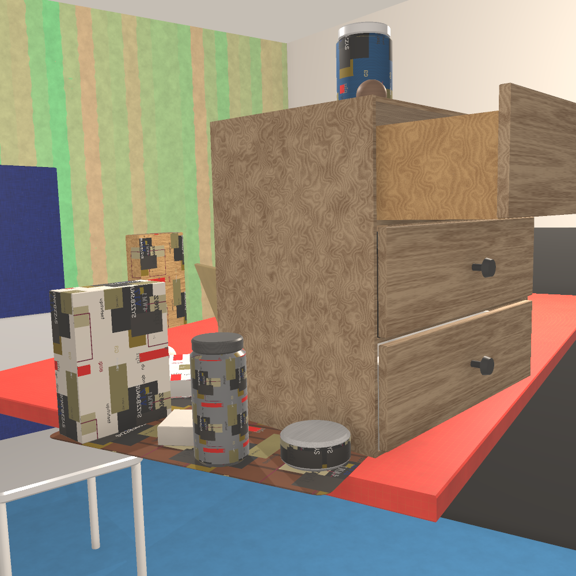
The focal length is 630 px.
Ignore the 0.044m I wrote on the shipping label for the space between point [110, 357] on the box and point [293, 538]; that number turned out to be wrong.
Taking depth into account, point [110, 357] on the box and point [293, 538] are 1.63m apart.
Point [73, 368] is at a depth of 0.822m.
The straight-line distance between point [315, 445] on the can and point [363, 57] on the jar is 0.53m.
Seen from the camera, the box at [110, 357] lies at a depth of 0.85m.
